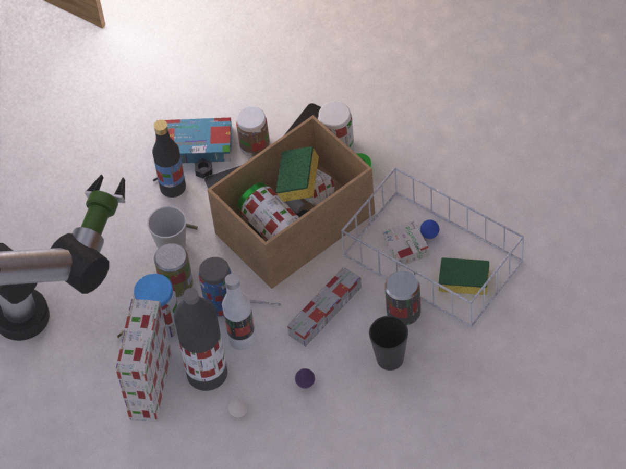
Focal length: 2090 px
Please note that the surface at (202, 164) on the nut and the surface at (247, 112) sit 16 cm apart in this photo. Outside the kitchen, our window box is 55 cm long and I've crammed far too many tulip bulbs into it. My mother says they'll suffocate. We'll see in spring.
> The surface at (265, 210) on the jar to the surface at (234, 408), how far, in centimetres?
44 cm.
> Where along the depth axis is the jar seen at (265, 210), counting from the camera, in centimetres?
445 cm.
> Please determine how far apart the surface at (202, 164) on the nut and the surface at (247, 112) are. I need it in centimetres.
16 cm.
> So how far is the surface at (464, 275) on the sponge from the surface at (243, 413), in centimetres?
56 cm.
